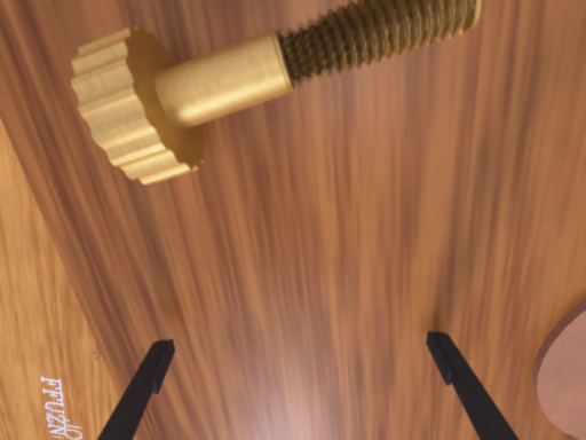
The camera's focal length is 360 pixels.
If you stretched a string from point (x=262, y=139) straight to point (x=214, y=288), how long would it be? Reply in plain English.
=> The Euclidean distance from point (x=262, y=139) to point (x=214, y=288) measures 6.3cm.
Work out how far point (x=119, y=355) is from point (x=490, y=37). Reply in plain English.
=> Straight-line distance, point (x=119, y=355) to point (x=490, y=37): 18.6cm.
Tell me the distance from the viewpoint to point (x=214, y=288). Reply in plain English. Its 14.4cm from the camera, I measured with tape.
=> The z-distance from the camera to point (x=214, y=288) is 14.4cm.
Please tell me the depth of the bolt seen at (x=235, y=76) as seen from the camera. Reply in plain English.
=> The bolt seen at (x=235, y=76) is at a depth of 8.7cm.
